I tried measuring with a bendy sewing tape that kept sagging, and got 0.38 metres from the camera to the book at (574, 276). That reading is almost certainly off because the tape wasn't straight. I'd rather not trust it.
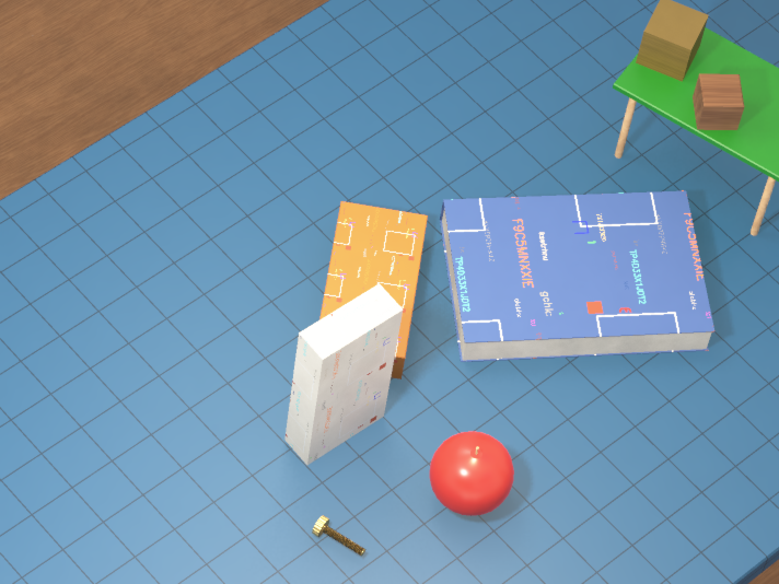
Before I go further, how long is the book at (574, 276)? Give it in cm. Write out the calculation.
Depth ≈ 296.0 cm
Endpoints: (449, 281), (702, 269)
Size in pixels = √((702 − 449)² + (281 − 269)²) = 253 px
Focal length ≈ 3070 px
True size = depth × size in pixels / focal length = 296.0 × 253 / 3070 = 24.4 cm
